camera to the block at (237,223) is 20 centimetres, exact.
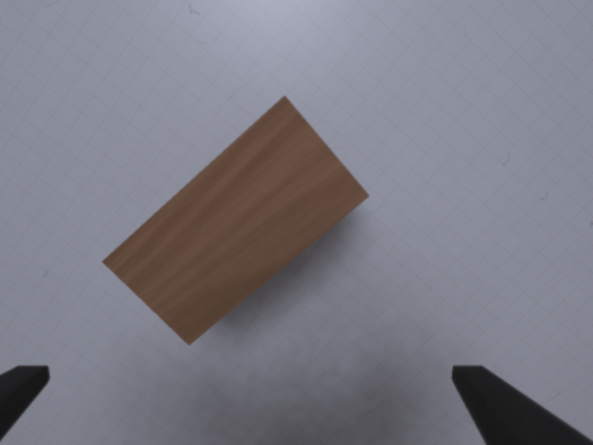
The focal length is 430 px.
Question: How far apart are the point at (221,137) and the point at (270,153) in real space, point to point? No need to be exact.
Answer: Straight line: 10 centimetres.

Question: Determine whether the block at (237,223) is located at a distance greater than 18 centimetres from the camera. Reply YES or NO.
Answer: YES.

